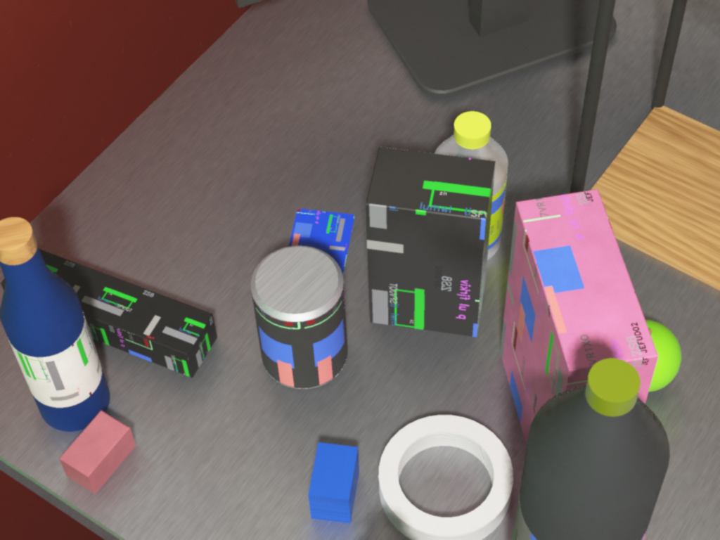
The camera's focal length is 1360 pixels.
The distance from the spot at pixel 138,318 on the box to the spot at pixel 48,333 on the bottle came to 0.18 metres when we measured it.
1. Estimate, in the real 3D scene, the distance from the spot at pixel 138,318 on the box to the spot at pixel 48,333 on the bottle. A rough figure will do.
You said it's 0.18 metres.
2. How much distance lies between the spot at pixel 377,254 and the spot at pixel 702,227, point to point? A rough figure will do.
I get 0.42 metres.
